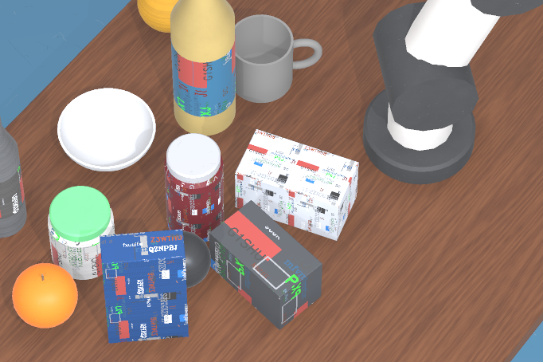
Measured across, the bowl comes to 0.12 metres.
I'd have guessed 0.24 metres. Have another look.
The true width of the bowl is 0.12 metres.
